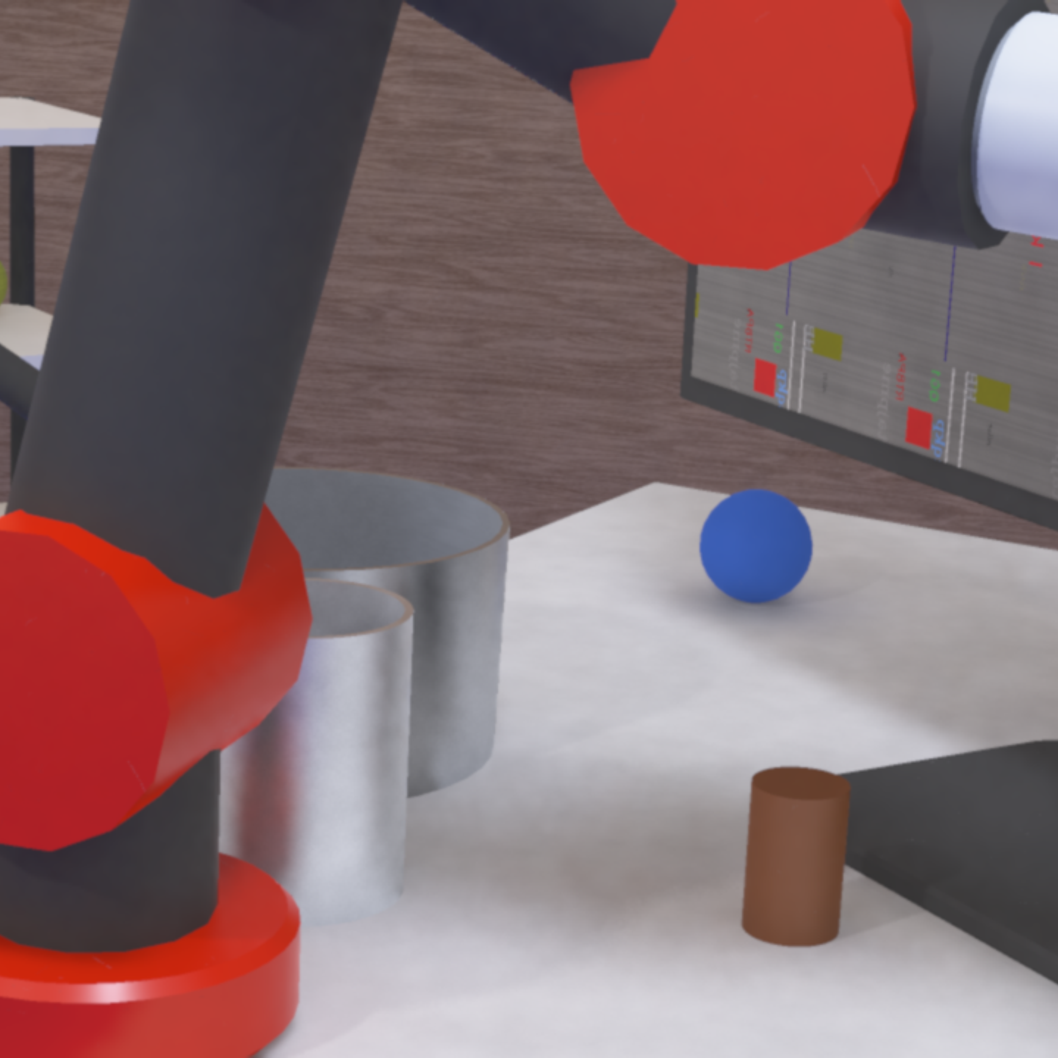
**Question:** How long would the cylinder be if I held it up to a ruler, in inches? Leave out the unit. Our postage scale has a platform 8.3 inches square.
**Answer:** 2.4

